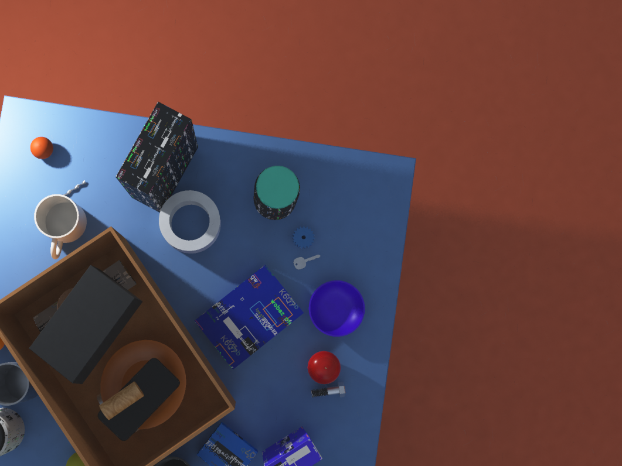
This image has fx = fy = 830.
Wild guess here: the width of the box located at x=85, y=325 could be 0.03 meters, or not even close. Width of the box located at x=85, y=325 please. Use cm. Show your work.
Distance from the camera: about 142.0 cm
Endpoints: (59, 306), (111, 344)
Apparent size = sqrt((111 - 59)^2 + (344 - 306)^2) = 64 px
True size = distance from the camera * apparent size / focal length = 142.0 * 64 / 830 = 10.9 cm
